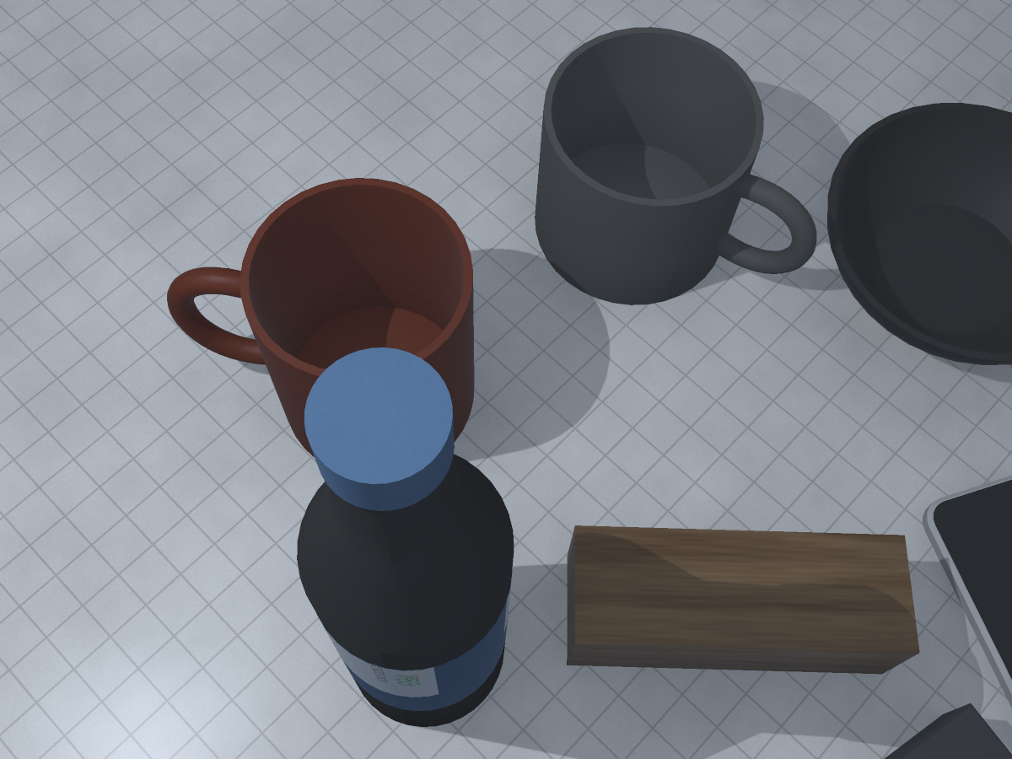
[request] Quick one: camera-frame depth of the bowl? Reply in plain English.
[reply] 52cm from the camera.
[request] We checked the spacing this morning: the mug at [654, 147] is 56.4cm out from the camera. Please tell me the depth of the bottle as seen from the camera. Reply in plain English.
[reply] That's 27.3cm.
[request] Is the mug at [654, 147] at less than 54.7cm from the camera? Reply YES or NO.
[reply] NO
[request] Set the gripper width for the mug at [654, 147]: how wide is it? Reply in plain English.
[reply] 9.9cm
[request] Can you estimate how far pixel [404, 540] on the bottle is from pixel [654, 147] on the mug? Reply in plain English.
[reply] I get 34.3cm.
